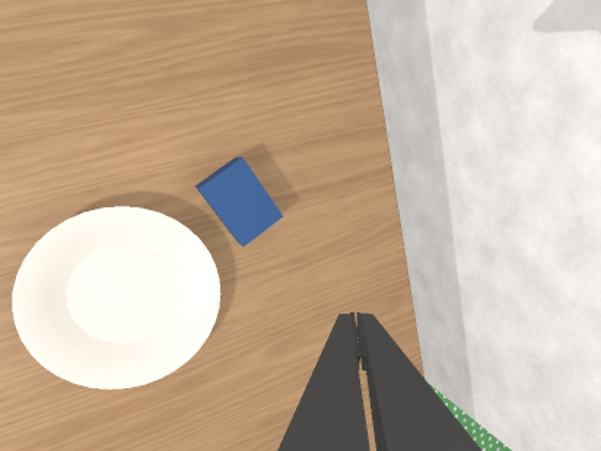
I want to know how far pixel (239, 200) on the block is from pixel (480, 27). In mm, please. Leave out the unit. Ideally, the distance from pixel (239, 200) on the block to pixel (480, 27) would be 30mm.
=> 417
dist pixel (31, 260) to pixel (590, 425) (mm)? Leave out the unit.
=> 707
